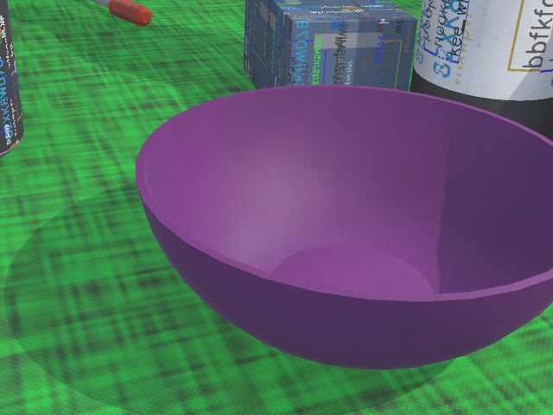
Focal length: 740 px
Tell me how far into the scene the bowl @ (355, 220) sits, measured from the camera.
339 mm

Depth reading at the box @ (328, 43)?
416 mm

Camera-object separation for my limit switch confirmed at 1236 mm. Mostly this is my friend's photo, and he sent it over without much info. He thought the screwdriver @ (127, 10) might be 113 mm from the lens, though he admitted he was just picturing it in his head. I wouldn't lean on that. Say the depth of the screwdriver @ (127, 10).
617 mm

